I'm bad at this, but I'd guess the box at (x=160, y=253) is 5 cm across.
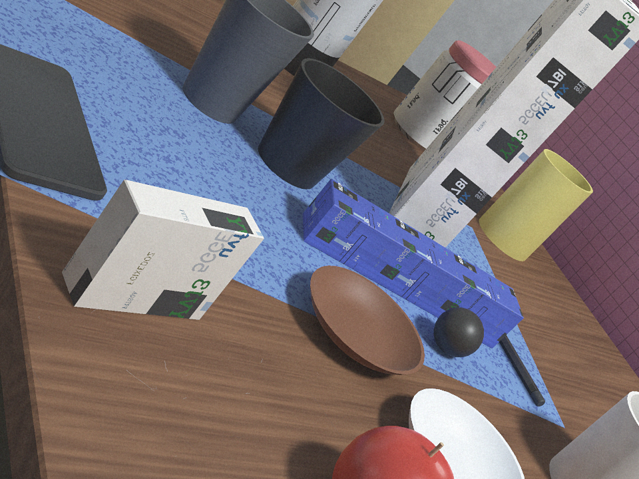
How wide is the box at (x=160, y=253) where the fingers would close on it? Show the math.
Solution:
Depth ≈ 49.8 cm
Edge pixels: (84, 239), (235, 274)
Apparent size = √((235 - 84)² + (274 - 239)²) = 155 px
Focal length ≈ 880 px
True size = depth × apparent size / focal length = 49.8 × 155 / 880 = 8.8 cm
